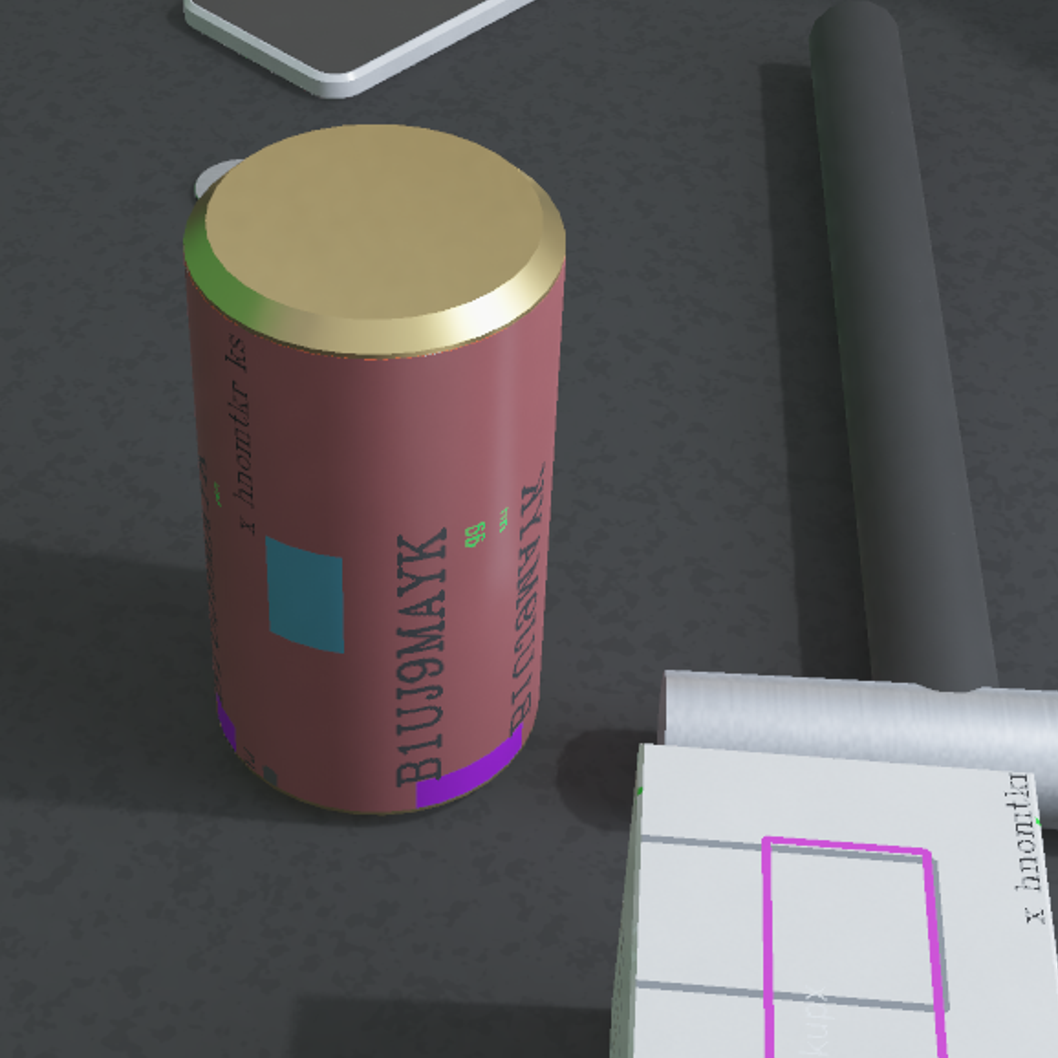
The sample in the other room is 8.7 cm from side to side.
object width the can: 6.3 cm.
